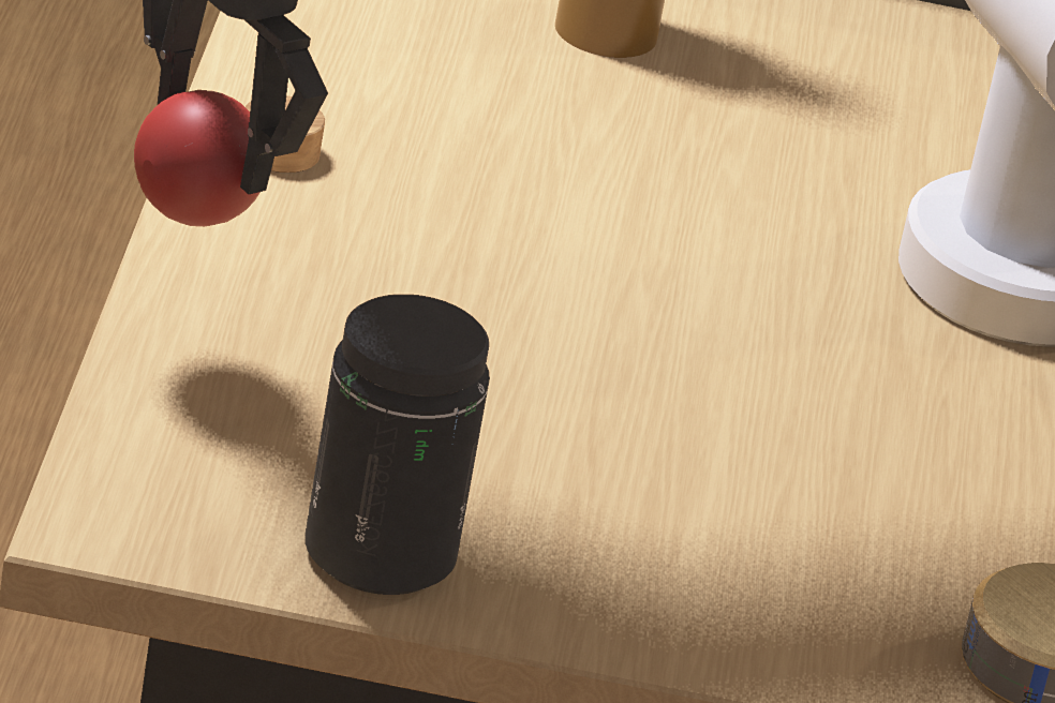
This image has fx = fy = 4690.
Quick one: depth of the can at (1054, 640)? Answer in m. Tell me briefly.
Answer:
The can at (1054, 640) sits 2.2 meters from the camera.
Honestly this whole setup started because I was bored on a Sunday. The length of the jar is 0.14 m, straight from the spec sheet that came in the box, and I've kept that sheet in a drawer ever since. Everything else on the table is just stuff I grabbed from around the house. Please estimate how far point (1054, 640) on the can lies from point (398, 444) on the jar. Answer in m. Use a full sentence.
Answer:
The Euclidean distance from point (1054, 640) on the can to point (398, 444) on the jar measures 0.32 meters.
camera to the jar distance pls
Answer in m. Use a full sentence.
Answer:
The distance between the lens and the jar is 2.14 meters.
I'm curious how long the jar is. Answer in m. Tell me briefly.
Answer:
The longest visible dimension of the jar is 0.14 meters.
